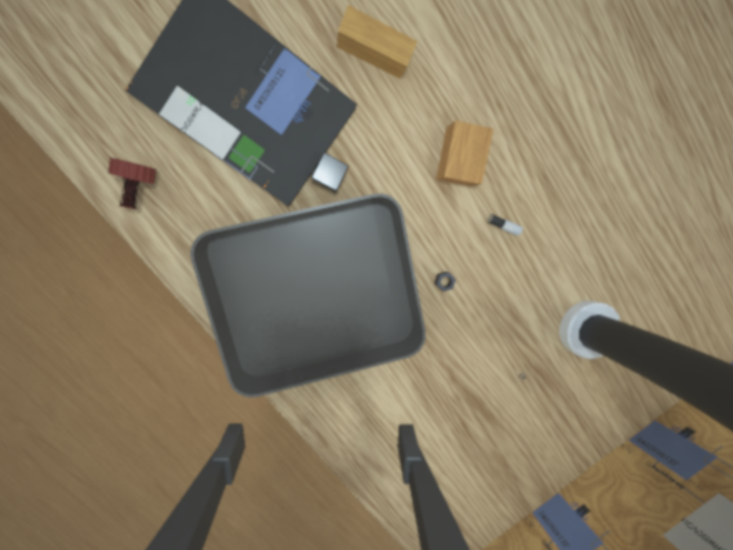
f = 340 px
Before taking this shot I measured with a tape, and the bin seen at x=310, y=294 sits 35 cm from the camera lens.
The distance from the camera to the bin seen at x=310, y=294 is 35 cm.
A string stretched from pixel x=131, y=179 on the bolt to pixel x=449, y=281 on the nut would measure 32 cm.
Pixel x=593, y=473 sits 43 cm from the camera.
